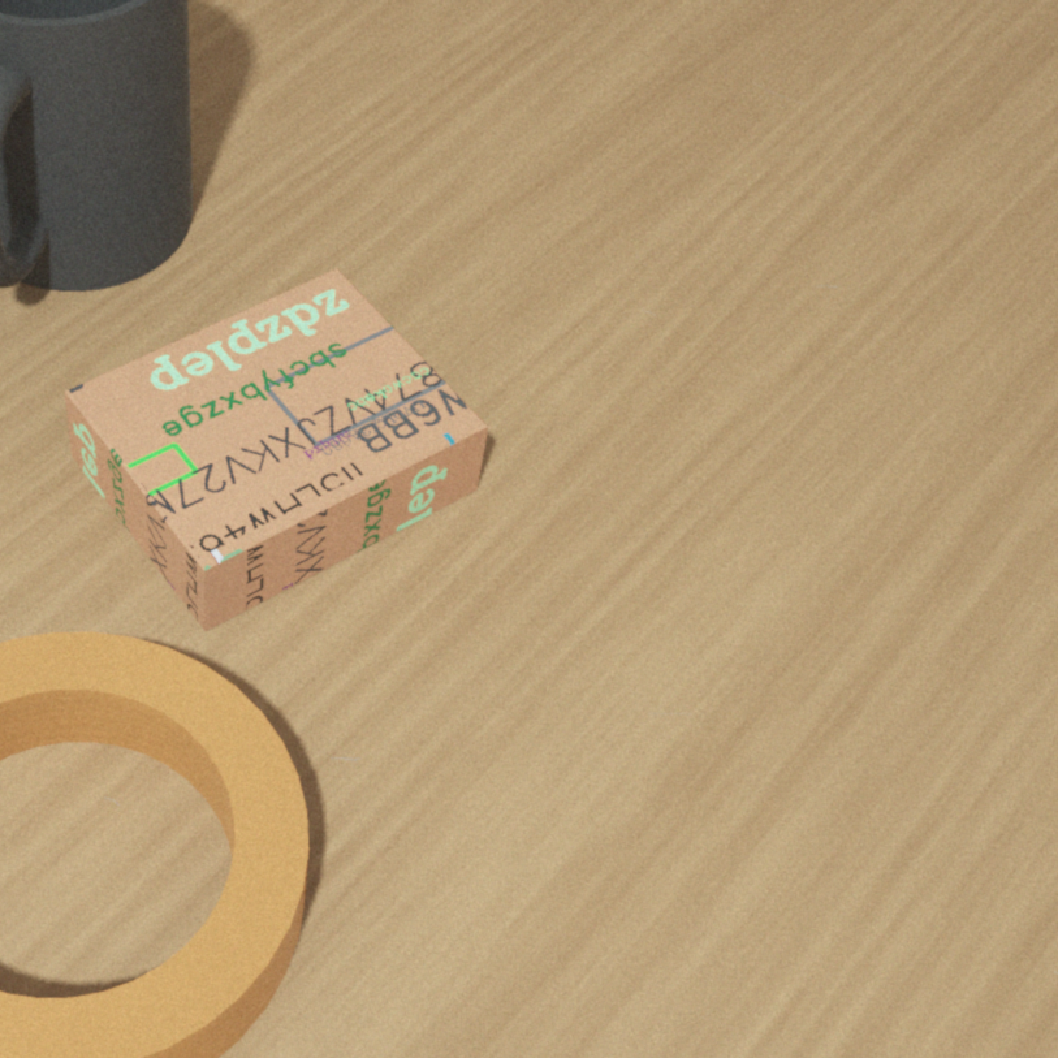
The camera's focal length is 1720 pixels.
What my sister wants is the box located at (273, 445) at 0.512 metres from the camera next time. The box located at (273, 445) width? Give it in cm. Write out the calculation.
Distance ≈ 45.8 cm
Opposite edges: (120, 519), (423, 361)
Size in pixels = √((423 - 120)² + (519 - 361)²) = 342 px
Real size = distance × size in pixels / focal length = 45.8 × 342 / 1720 = 9.1 cm
